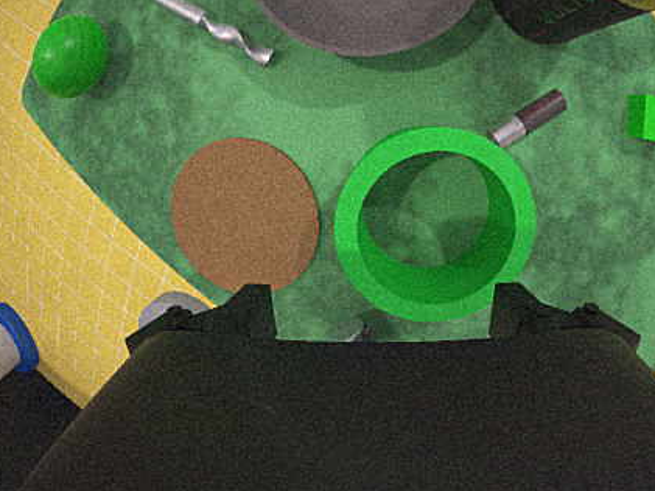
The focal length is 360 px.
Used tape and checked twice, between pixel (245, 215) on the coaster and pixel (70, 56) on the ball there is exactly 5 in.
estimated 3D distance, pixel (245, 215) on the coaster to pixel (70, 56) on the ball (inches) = 5
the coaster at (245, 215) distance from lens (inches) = 7.2
